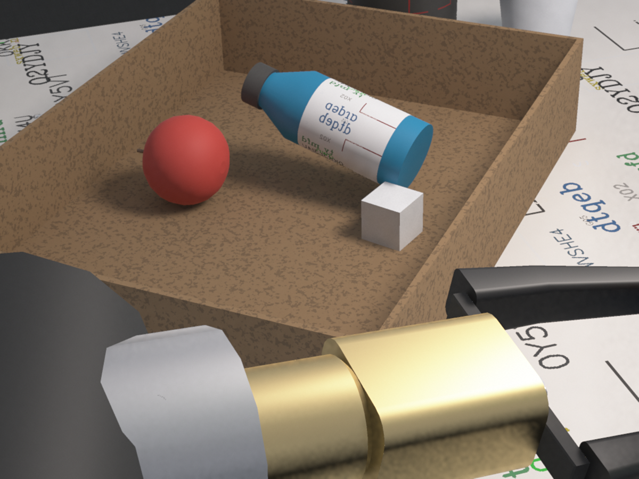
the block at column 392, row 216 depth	844 mm.
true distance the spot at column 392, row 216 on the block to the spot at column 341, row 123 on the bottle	74 mm.
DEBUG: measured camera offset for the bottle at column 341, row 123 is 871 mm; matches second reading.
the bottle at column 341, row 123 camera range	871 mm.
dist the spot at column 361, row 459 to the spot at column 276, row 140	605 mm.
